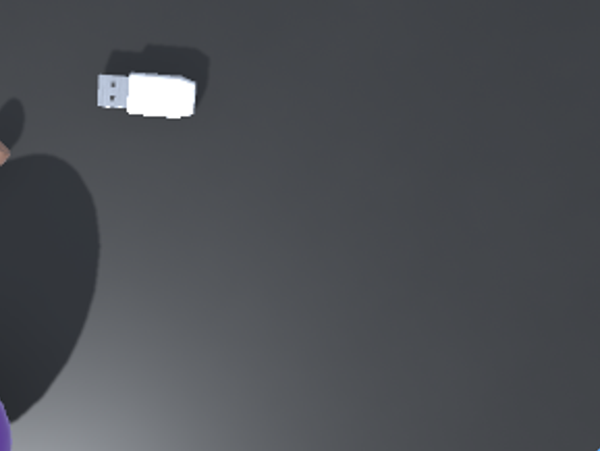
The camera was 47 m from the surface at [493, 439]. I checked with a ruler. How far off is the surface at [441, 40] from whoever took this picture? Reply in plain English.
Approximately 0.285 m.
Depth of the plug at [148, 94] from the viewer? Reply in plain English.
0.276 m.
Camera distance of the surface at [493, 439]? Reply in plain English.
I think there's been a mix-up: it looks like 0.315 m, not 47 m.
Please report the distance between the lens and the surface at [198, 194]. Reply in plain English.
Close to 0.291 m.
